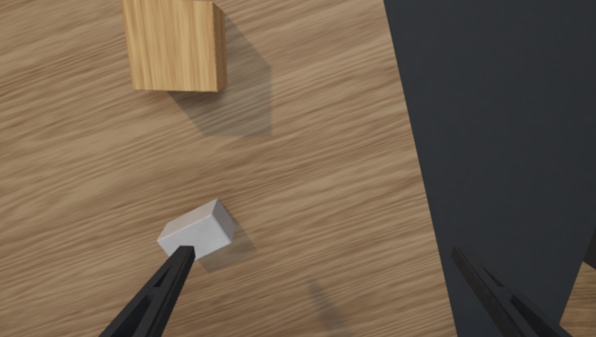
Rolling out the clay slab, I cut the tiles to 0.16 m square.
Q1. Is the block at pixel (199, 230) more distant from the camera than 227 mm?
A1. no

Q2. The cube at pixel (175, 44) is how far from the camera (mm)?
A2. 133 mm

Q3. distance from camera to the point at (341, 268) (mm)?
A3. 221 mm

